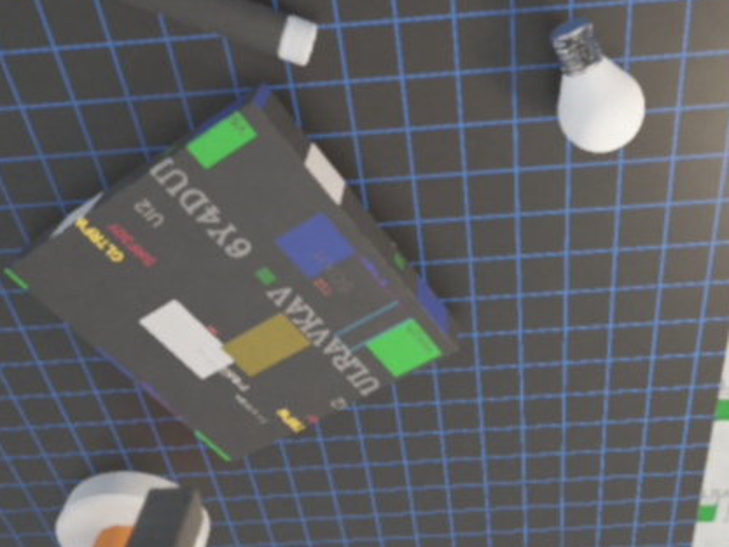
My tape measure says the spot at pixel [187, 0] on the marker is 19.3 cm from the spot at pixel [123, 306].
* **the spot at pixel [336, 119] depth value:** 41.6 cm.
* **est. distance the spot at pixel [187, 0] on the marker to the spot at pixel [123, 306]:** 19.3 cm.
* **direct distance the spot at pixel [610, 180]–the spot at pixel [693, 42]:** 8.9 cm.
